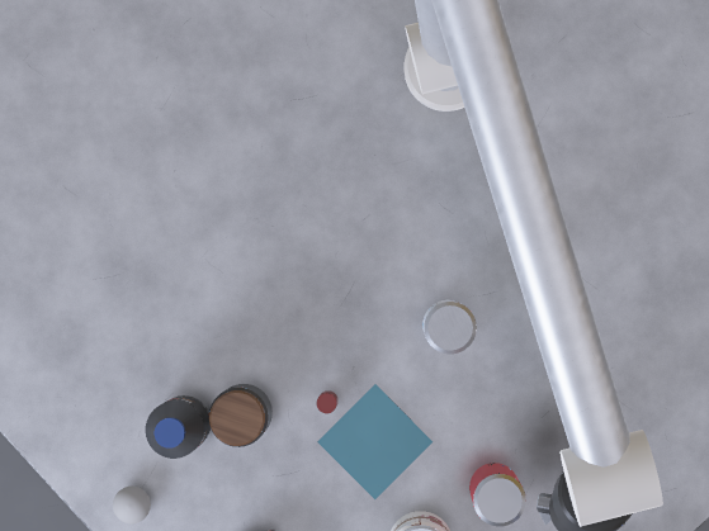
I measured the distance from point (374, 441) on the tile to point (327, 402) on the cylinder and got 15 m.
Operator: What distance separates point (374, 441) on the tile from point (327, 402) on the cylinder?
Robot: I think there's been a mix-up: it looks like 0.08 m, not 15 m.
